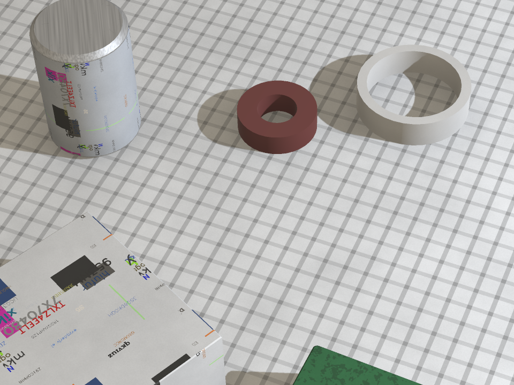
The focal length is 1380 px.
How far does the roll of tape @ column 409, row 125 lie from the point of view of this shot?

107.9 cm

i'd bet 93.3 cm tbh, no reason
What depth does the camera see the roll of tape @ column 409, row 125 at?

107.9 cm

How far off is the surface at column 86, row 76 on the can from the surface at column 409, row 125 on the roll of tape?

25.4 cm

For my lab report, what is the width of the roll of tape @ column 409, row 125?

9 cm

